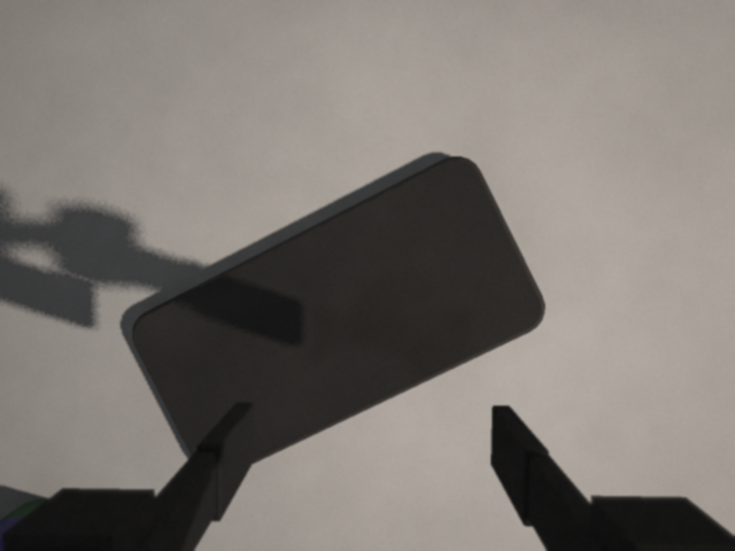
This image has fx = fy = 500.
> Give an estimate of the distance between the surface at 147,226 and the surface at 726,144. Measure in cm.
Around 23.5 cm.
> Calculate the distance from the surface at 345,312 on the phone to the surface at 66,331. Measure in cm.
About 12.2 cm apart.
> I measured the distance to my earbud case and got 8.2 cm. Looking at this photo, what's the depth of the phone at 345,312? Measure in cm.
Estimated at 19.9 cm.
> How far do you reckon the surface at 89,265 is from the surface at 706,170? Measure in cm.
Looks like 25.5 cm.
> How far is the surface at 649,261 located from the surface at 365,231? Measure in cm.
They're about 11.4 cm apart.
